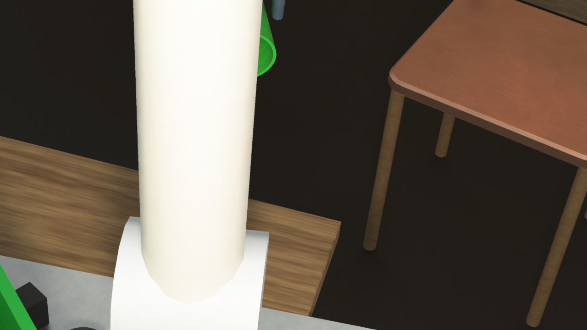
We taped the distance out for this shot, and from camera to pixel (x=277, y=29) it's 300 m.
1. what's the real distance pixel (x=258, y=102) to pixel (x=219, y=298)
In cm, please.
Close to 185.6 centimetres.
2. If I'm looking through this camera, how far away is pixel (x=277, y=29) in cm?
It looks closer to 295.1 centimetres, so I'd double-check that 300 m.
